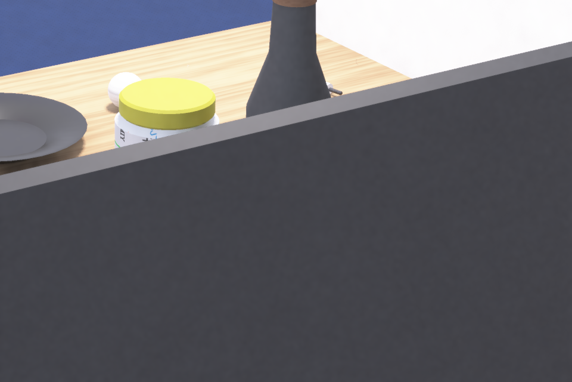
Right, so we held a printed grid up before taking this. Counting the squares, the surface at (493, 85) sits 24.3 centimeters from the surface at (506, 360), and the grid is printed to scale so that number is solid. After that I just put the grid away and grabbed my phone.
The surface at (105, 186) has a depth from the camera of 145.5 centimeters.
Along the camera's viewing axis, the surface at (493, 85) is 164.1 centimeters out.
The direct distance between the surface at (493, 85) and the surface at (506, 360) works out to 24.3 centimeters.
